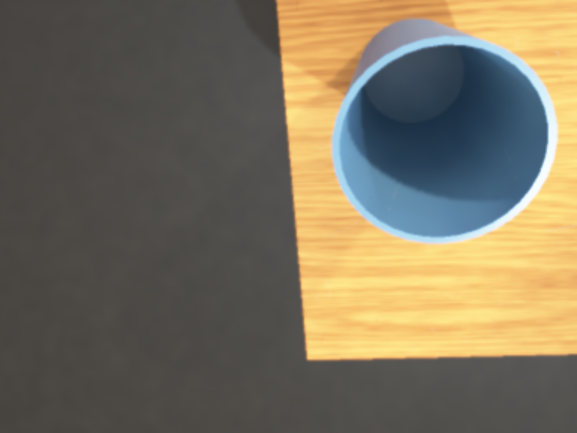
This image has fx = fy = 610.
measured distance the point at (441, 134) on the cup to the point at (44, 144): 23.7 cm
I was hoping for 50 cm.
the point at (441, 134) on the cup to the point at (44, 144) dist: 23.7 cm
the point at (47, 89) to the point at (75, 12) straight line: 5 cm
